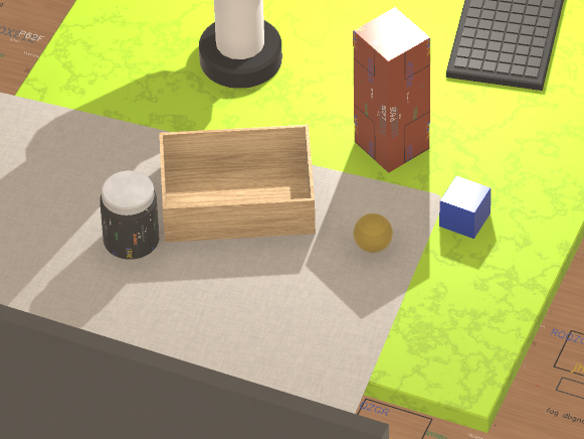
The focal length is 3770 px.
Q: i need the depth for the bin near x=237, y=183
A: 488cm
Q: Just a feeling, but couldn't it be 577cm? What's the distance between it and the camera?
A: 488cm
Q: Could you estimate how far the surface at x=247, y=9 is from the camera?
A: 493cm
